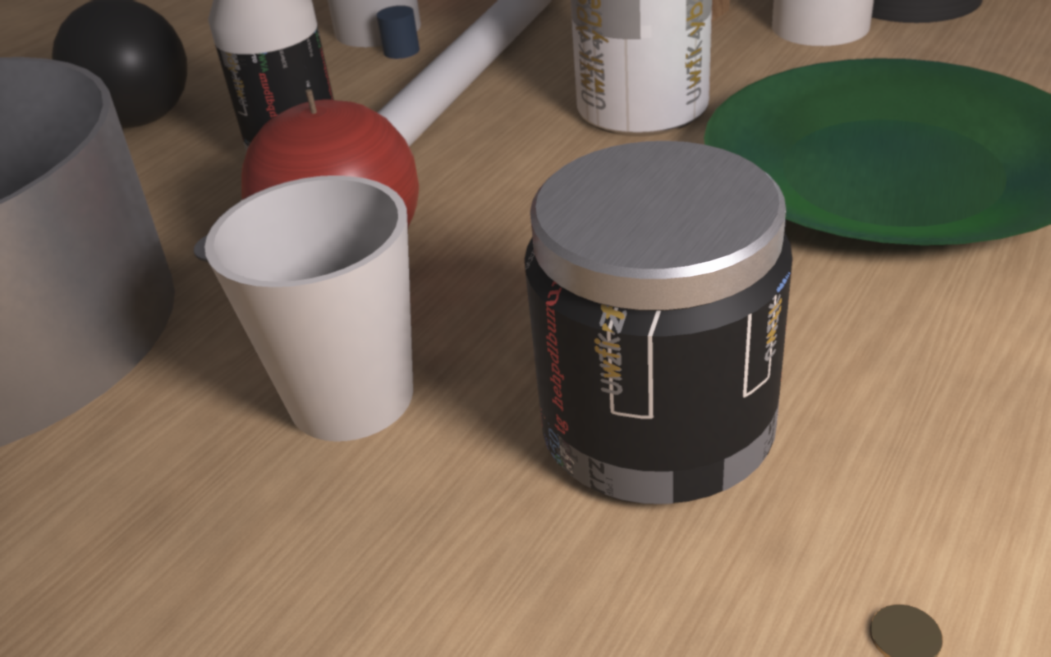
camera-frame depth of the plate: 504mm
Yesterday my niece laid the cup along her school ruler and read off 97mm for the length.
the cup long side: 97mm
